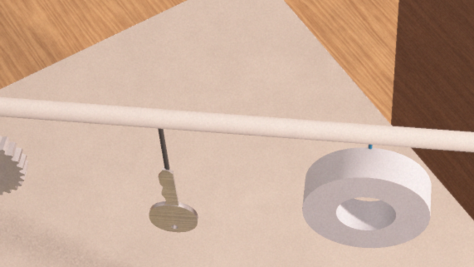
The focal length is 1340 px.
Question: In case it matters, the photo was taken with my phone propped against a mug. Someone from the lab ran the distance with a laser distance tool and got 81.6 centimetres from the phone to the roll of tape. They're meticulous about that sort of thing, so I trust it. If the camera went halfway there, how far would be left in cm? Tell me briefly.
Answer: Going by the figure you gave, it's 40.8 centimetres.

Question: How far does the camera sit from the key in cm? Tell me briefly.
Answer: Depth: 89.9 centimetres.

